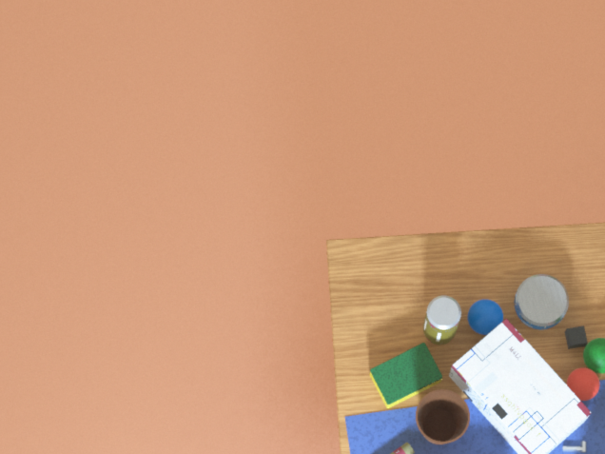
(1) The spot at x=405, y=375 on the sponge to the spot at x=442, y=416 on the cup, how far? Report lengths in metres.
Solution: 0.09
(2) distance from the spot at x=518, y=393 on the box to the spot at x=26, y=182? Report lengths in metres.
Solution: 1.44
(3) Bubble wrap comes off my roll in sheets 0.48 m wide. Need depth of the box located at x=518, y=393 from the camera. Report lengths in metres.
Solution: 3.17
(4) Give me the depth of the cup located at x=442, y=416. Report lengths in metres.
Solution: 3.25
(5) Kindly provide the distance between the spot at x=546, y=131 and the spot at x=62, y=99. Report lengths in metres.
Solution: 1
